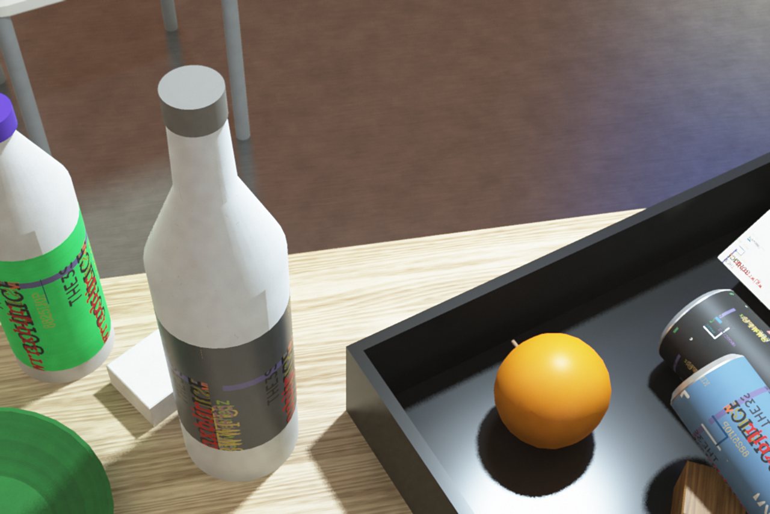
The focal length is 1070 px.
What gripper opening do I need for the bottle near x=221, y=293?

7 centimetres

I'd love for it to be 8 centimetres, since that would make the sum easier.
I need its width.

7 centimetres

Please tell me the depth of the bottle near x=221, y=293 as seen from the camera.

54 centimetres

